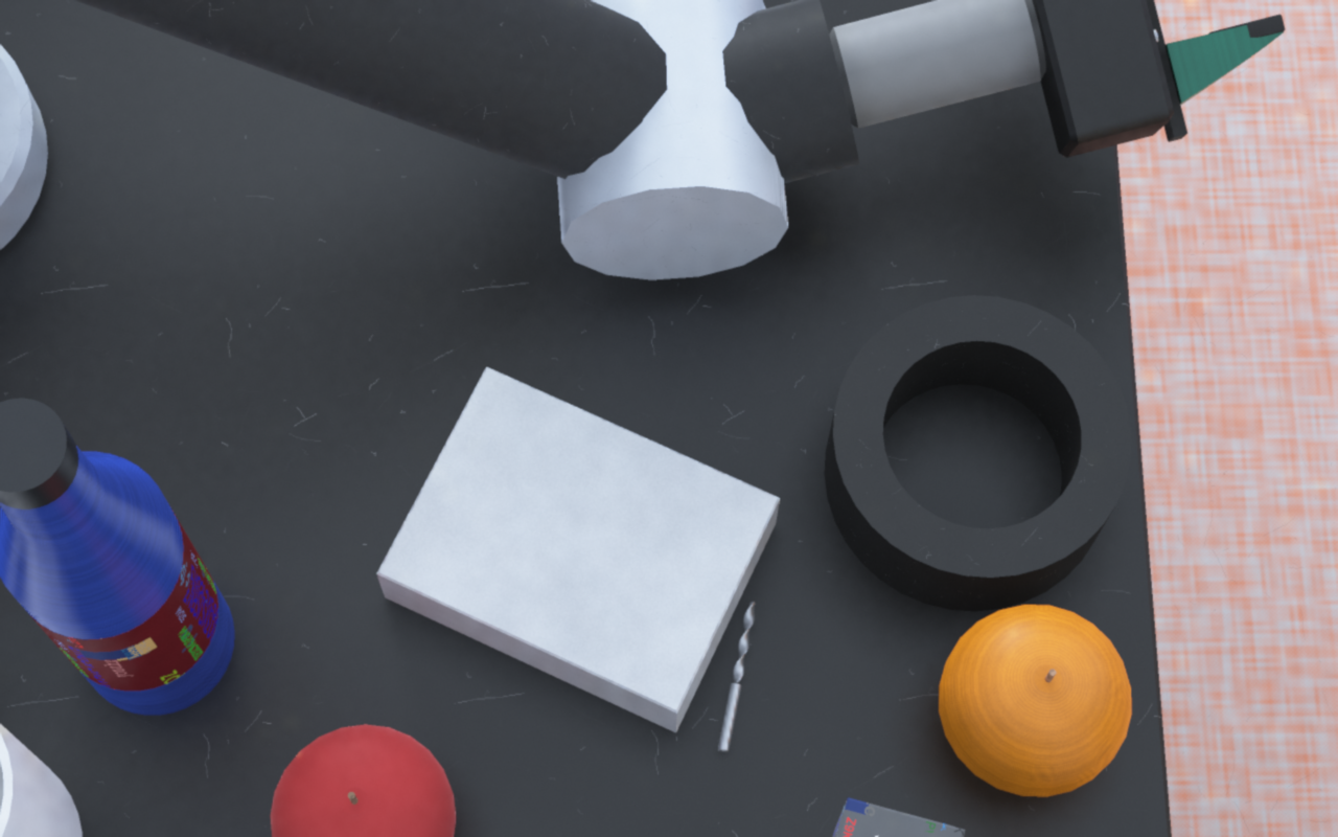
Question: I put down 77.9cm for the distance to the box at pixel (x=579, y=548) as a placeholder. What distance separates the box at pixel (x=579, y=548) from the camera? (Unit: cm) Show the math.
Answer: Actual size ≈ 12.8 cm
Endpoints: (428, 476), (731, 617)
Apparent size = √((731 − 428)² + (617 − 476)²) = 334 px
Focal length ≈ 2480 px
Distance from the camera = focal length × actual size / apparent size = 2480 × 12.8 / 334 = 95.0 cm
